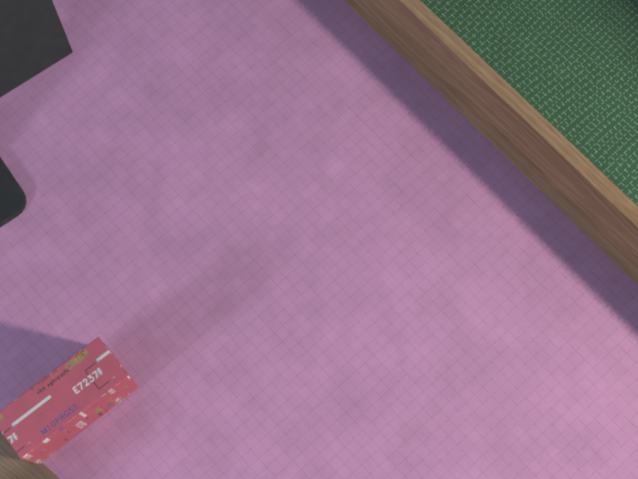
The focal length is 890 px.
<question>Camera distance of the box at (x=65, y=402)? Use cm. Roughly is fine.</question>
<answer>105</answer>
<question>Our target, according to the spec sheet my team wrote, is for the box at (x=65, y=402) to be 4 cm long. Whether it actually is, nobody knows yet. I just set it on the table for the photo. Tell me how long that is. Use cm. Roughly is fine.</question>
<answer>16</answer>
